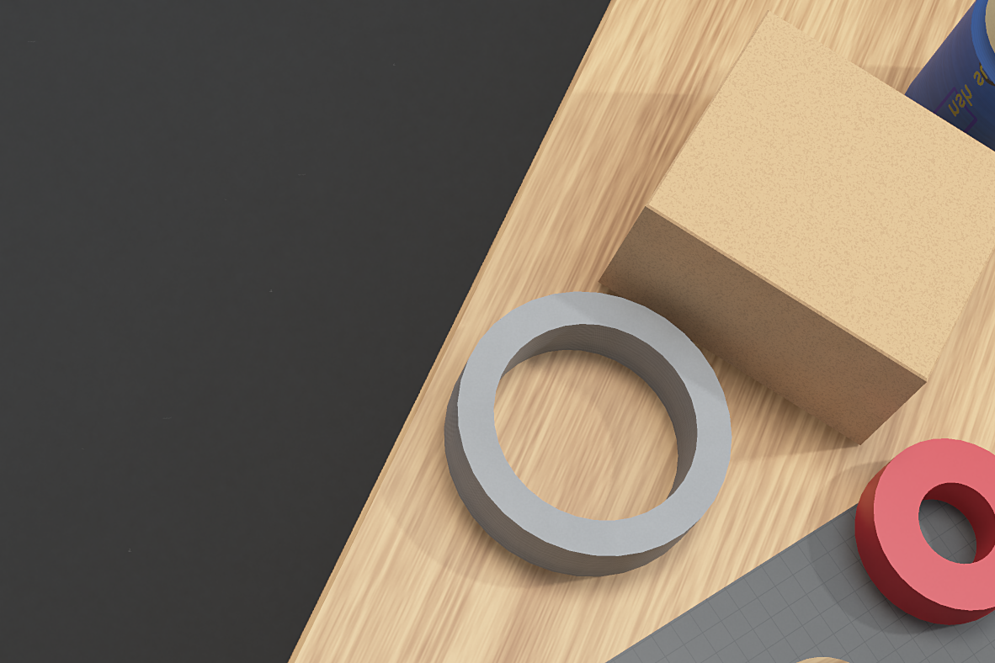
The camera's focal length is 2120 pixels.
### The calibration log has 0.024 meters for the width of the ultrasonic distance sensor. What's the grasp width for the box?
0.118 meters

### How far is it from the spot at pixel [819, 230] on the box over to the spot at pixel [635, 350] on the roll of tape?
0.082 meters

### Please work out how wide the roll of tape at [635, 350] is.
0.101 meters

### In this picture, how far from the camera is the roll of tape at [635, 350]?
0.789 meters

